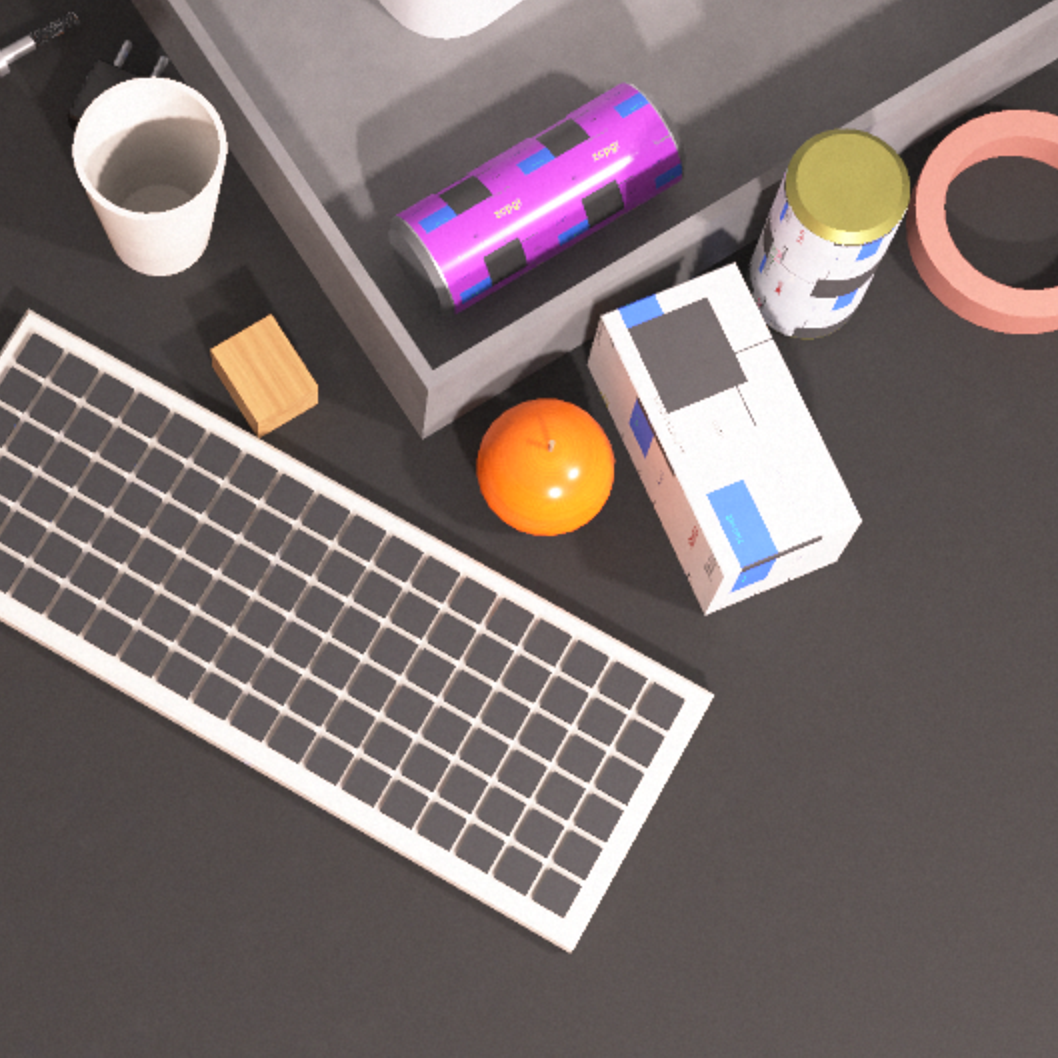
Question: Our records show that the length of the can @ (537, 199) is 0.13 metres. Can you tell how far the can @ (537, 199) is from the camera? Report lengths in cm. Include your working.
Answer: Actual span = 13.0 cm (your figure)
Edges: (406, 276), (671, 120)
Span in pixels = √((671 - 406)² + (276 - 120)²) = 308 px
Focal length ≈ 3160 px
Distance = focal length · actual span / span in pixels = 3160 · 13.0 / 308 = 133.4 cm
